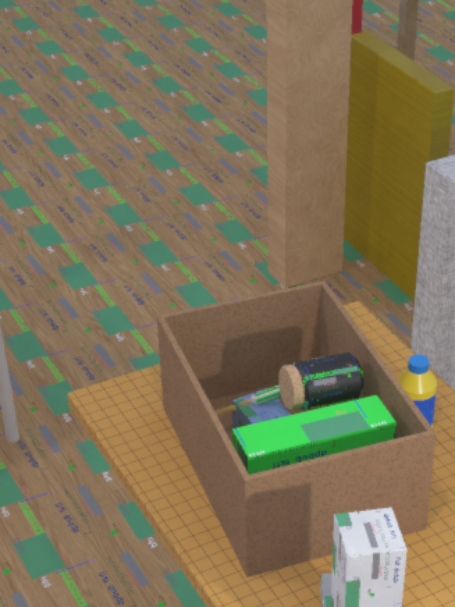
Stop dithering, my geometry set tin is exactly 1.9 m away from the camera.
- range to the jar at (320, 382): 1.8 m.
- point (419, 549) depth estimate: 1.7 m.
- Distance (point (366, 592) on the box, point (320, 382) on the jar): 0.4 m.
